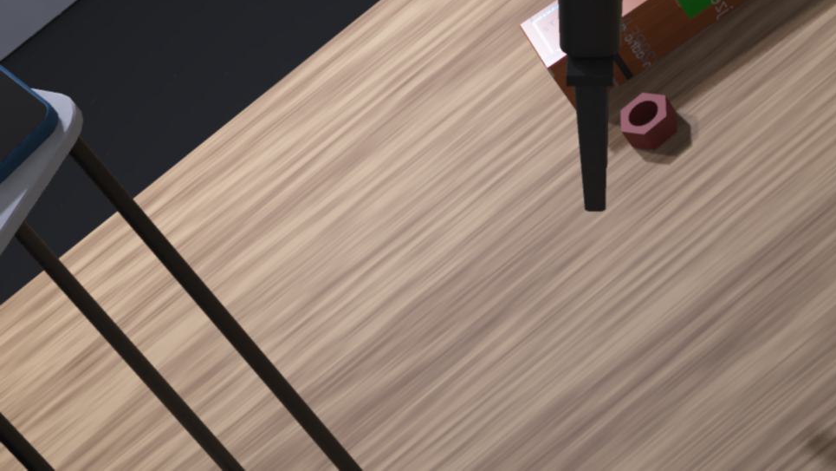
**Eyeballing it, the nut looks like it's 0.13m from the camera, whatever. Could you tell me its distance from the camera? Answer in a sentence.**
I'd say 1.96m.

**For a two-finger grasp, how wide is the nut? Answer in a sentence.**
It measures about 0.03m.

